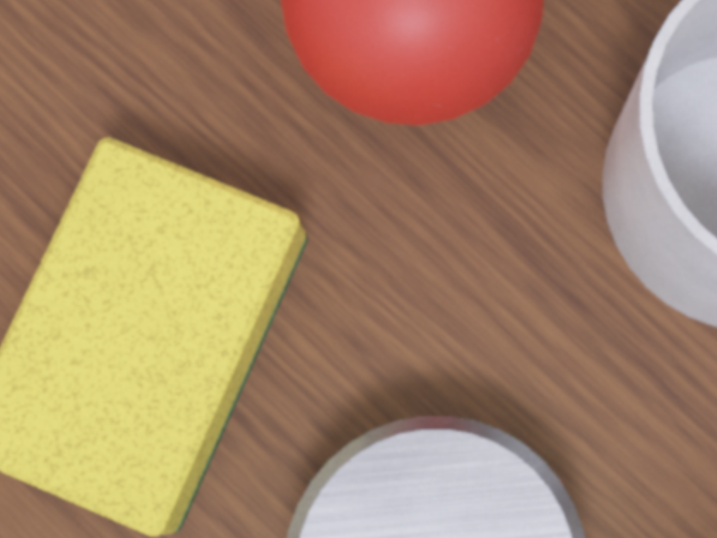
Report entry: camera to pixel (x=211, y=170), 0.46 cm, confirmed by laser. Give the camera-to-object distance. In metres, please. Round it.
0.46 cm can't be right. It looks like about 0.46 m.
